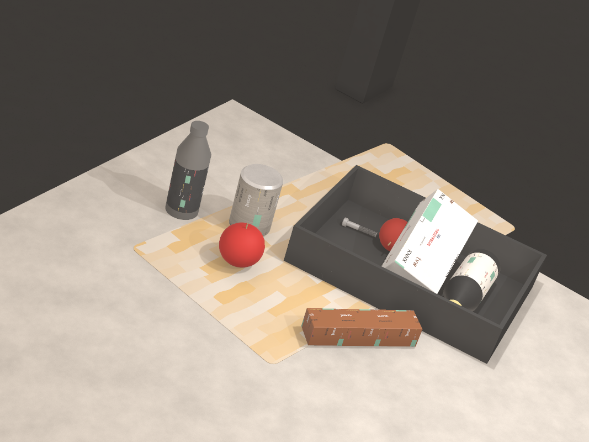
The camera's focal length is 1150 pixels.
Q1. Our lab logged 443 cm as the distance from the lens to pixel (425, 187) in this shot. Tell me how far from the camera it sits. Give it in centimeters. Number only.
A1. 443

